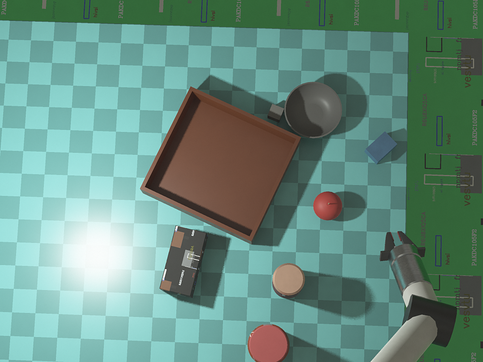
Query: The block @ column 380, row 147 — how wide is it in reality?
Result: 0.04 m
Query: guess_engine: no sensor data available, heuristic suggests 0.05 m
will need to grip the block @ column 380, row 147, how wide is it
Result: 0.04 m
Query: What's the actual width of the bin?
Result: 0.26 m
